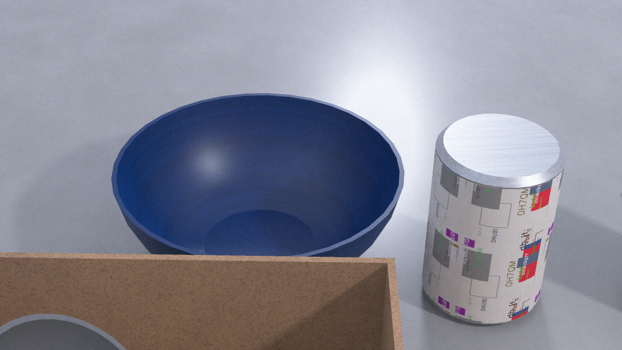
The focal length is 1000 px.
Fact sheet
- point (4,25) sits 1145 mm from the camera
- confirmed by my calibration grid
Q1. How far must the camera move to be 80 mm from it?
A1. 1065 mm.

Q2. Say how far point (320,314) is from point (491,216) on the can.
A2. 136 mm.

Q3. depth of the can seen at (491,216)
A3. 692 mm.

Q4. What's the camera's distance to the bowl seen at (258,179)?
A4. 875 mm.

